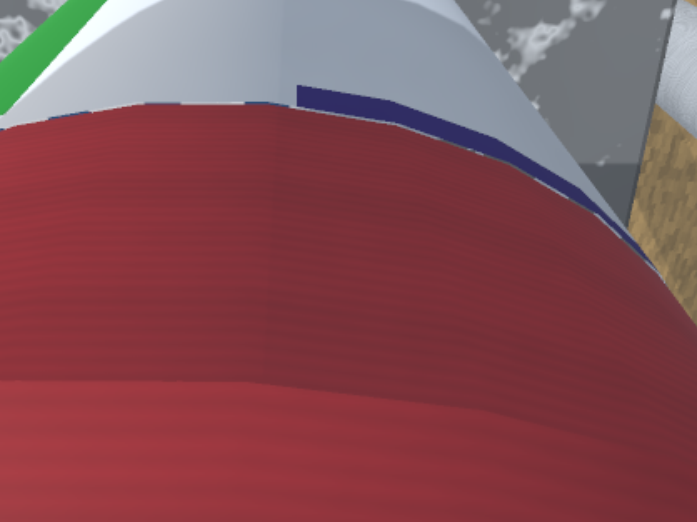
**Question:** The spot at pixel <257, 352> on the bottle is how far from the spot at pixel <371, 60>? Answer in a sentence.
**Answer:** The vector from the spot at pixel <257, 352> on the bottle to the spot at pixel <371, 60> has a length of 0.022 meters.

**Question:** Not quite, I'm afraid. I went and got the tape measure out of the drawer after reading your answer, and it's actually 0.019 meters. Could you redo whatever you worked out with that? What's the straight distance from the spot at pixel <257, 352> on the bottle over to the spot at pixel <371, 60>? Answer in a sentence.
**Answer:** Taking depth into account, the spot at pixel <257, 352> on the bottle and the spot at pixel <371, 60> are 0.019 meters apart.

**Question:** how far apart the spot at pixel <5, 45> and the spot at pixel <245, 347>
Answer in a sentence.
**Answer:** The segment joining the spot at pixel <5, 45> and the spot at pixel <245, 347> has a length of 0.104 meters.

